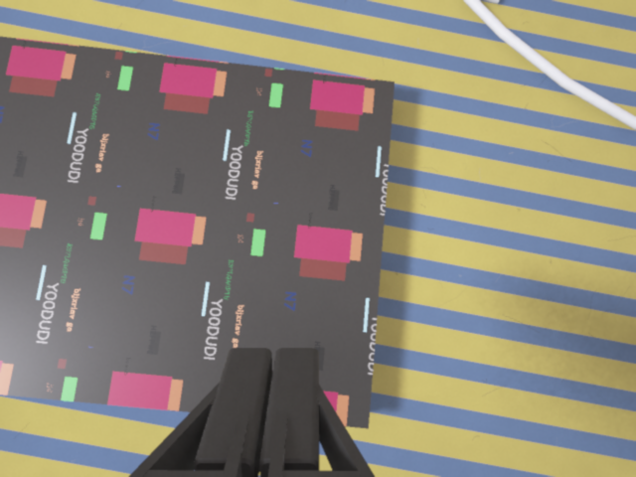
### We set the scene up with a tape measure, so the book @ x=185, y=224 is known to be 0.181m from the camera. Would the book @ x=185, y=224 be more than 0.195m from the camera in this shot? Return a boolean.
False

